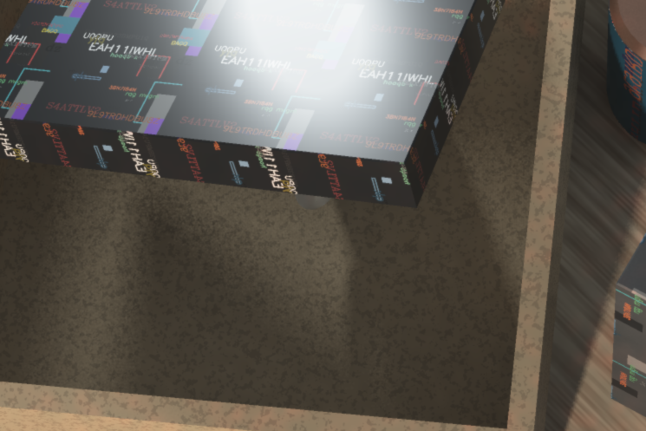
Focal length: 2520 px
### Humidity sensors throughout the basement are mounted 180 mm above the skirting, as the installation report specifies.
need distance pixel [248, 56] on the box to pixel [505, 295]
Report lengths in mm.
194 mm

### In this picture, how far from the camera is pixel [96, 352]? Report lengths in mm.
1260 mm

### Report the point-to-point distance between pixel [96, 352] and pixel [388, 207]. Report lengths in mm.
164 mm

